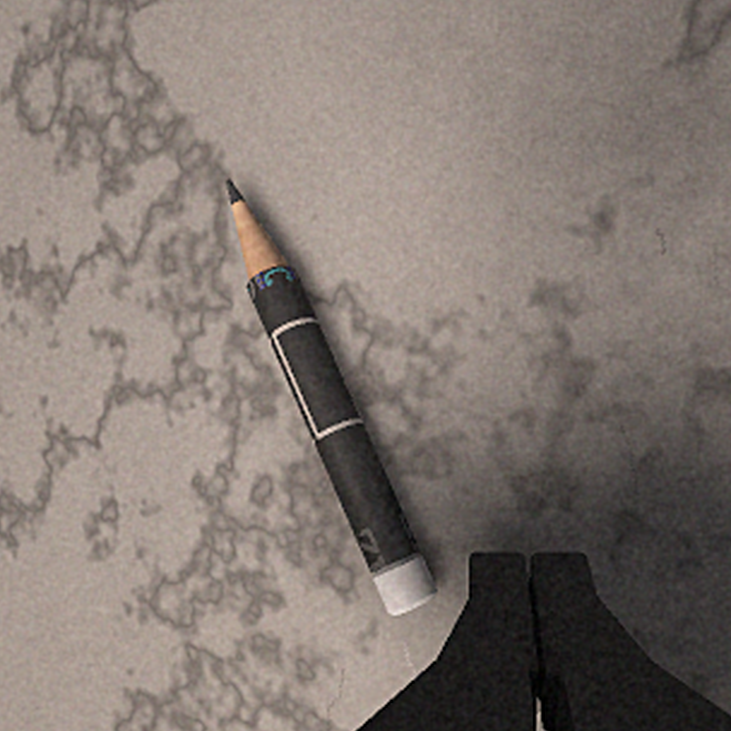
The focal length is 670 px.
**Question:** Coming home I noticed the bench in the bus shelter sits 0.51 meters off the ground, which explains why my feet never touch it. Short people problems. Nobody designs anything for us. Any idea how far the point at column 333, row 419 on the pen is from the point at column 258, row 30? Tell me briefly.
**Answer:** They're about 0.08 meters apart.

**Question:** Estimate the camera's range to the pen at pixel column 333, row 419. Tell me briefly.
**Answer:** Looks like 0.13 meters.

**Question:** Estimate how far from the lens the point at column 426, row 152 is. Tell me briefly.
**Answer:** The camera is 0.13 meters from the point at column 426, row 152.

